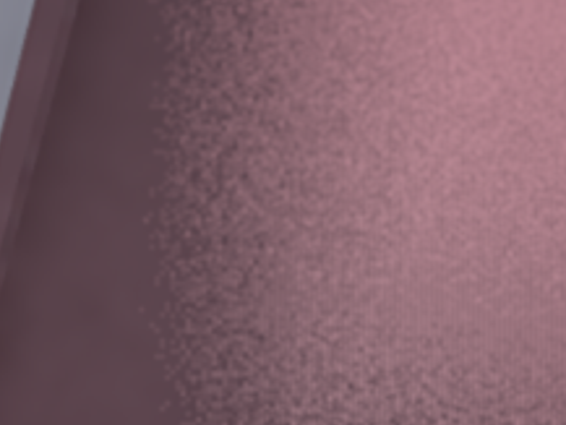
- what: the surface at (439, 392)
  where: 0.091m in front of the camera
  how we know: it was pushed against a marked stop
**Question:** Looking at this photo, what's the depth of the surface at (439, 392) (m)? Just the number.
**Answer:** 0.091

